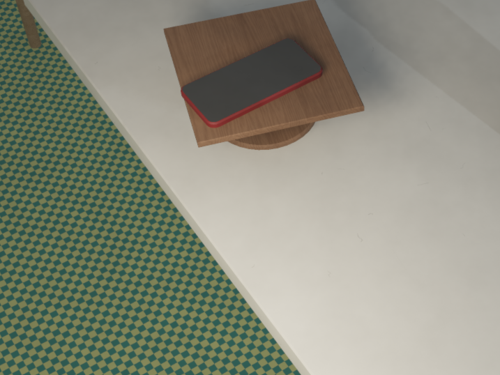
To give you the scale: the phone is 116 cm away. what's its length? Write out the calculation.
Depth ~ 116.0 cm (from the question)
Edges: (193, 109), (308, 54)
Span in pixels = sqrt((308 - 193)**2 + (109 - 54)**2) = 127 px
Focal length ~ 990 px
Real span = depth * span in pixels / focal length = 116.0 * 127 / 990 = 14.9 cm
